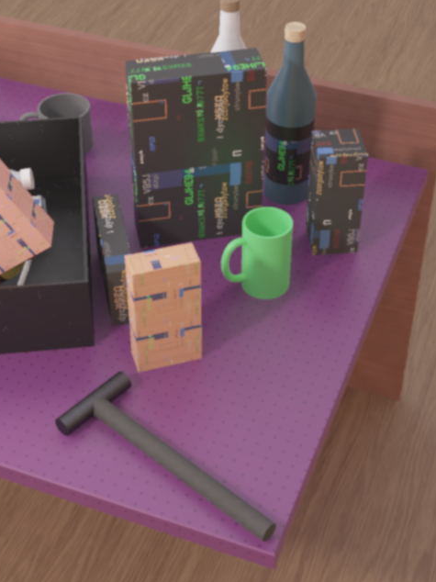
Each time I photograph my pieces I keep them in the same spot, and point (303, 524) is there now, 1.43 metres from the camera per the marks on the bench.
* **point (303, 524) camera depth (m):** 1.43
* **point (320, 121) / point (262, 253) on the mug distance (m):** 0.32
